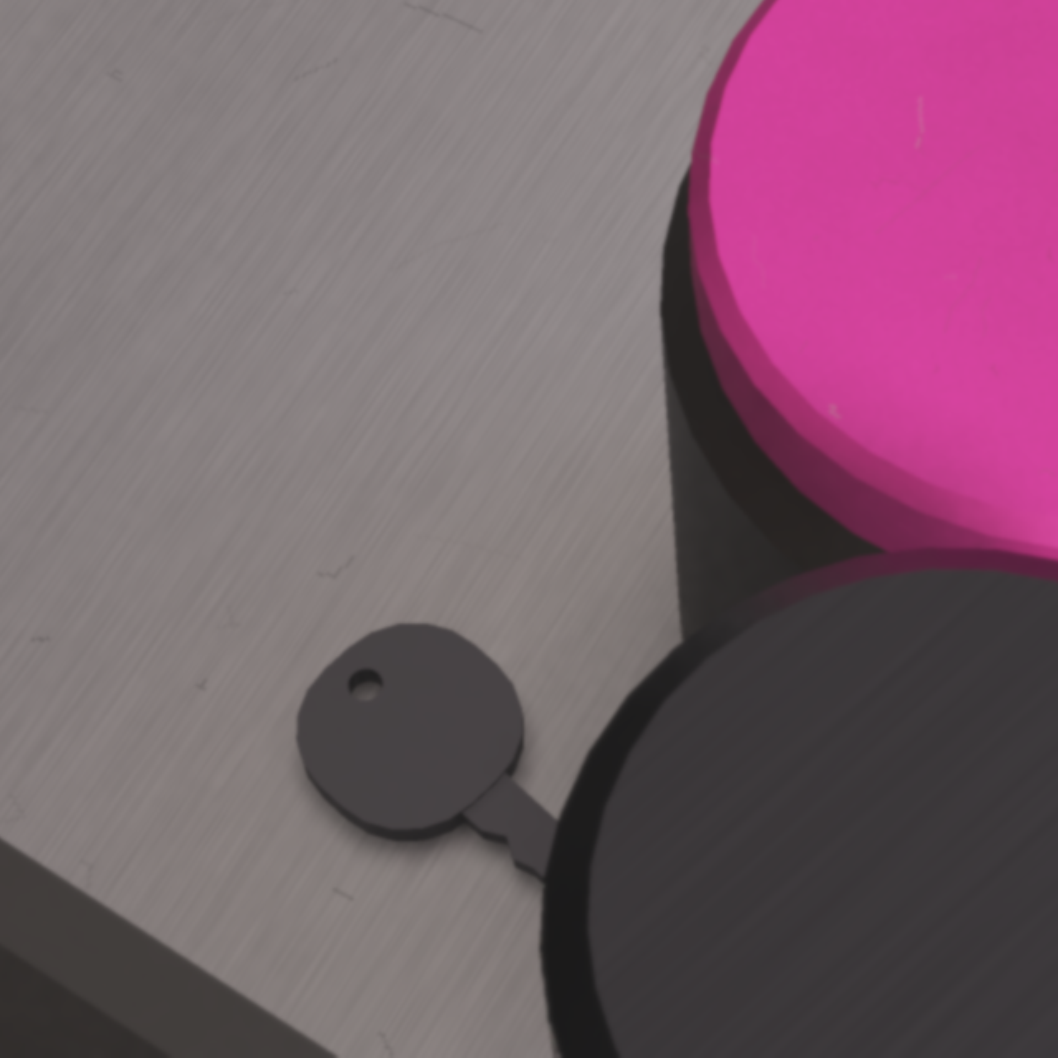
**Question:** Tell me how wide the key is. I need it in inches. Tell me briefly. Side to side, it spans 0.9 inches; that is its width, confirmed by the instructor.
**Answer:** 0.9 inches wide.

